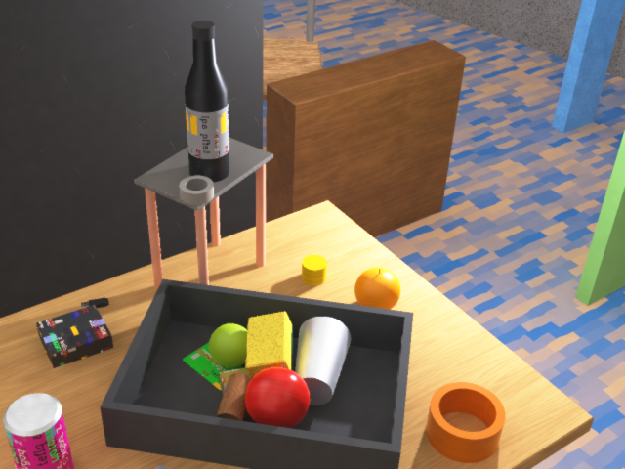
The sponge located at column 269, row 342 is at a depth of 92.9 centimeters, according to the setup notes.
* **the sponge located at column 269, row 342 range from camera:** 92.9 centimeters
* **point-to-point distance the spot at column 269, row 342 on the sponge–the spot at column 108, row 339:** 20.8 centimeters
